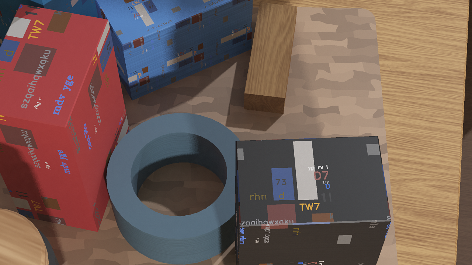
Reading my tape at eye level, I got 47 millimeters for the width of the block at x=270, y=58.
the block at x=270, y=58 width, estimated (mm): 47
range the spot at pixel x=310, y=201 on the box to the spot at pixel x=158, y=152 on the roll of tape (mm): 280
